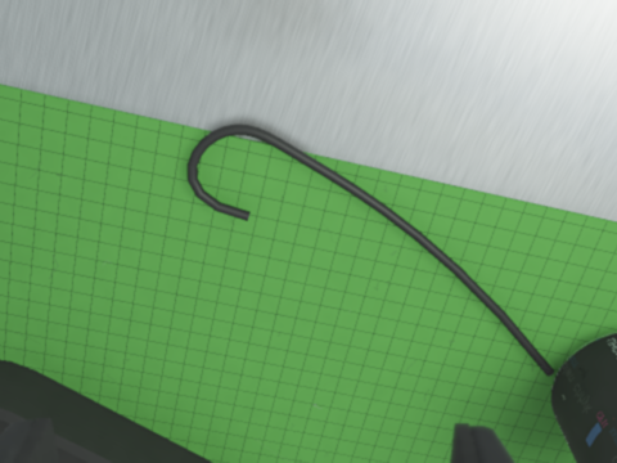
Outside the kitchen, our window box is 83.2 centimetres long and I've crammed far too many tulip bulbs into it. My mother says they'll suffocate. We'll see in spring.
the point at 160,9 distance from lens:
30.4 centimetres
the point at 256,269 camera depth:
35.5 centimetres
